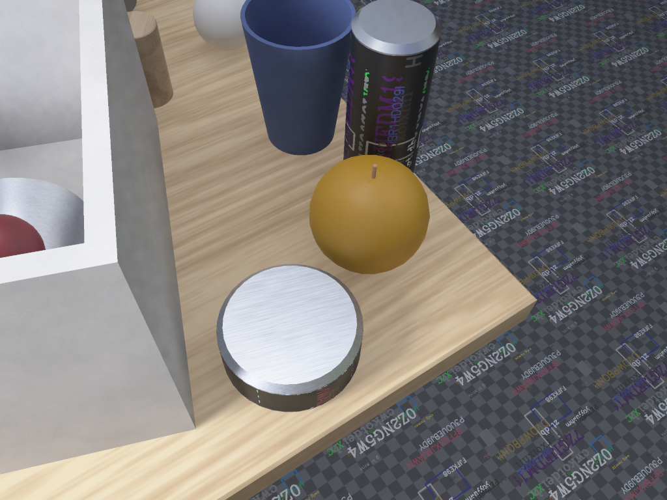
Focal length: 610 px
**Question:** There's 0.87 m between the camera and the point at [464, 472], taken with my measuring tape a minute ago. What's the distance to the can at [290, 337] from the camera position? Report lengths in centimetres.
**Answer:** 27.7 cm

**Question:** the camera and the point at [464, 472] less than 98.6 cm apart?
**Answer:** yes

